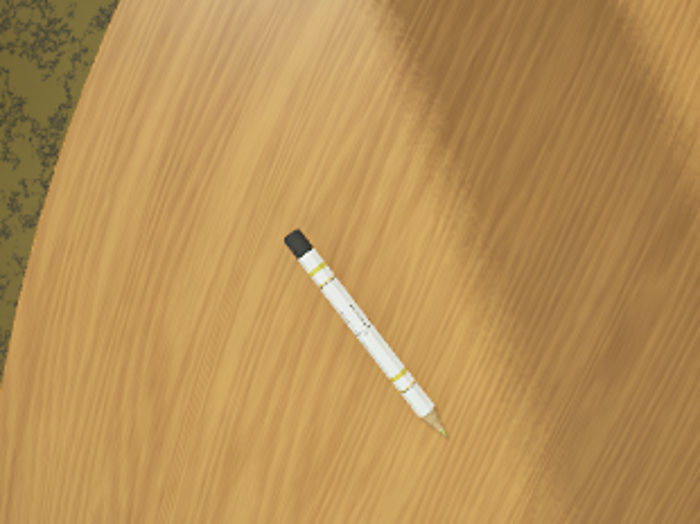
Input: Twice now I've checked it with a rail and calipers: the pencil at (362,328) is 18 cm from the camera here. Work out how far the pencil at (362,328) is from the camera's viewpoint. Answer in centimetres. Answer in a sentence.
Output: Relative to the camera, the pencil at (362,328) sits at a depth of 18 cm.
